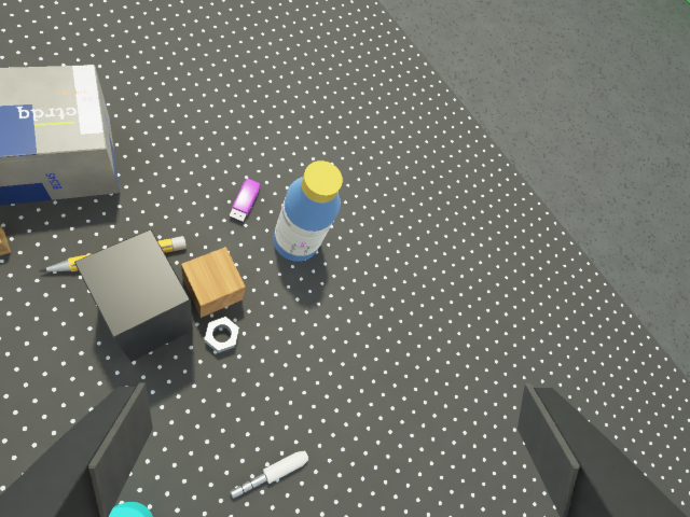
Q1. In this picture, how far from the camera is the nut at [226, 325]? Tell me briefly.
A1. The camera is separated from the nut at [226, 325] by 0.442 meters.

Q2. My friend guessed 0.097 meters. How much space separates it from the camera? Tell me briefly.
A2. The z-distance from the camera to the nut at [226, 325] is 0.442 meters.

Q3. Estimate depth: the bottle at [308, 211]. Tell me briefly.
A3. In camera coordinates, the bottle at [308, 211] has a depth of 0.405 meters.

